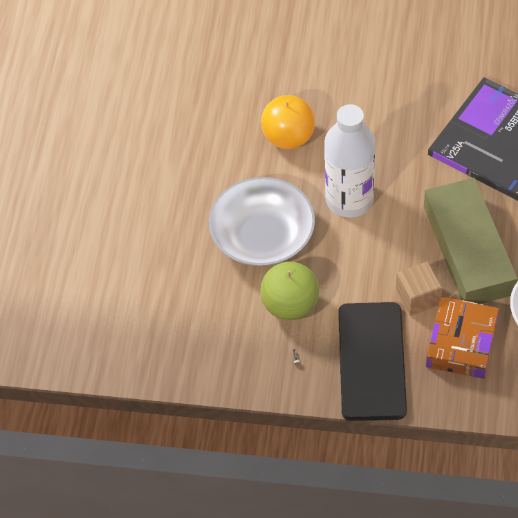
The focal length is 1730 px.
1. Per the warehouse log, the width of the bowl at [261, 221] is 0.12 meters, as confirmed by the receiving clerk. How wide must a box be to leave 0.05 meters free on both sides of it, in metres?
0.22
